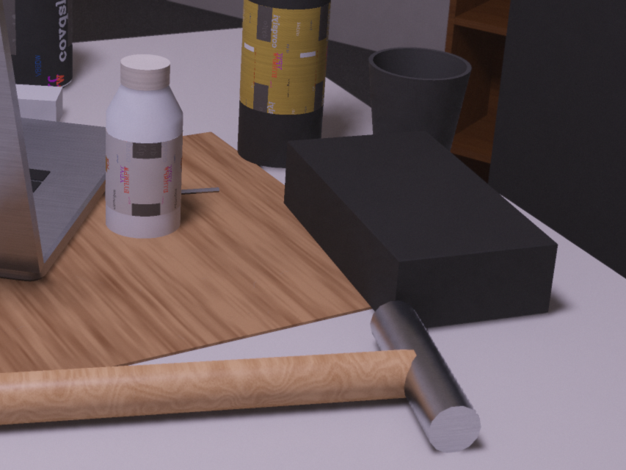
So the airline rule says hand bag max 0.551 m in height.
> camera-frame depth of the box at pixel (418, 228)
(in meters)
0.838 m.
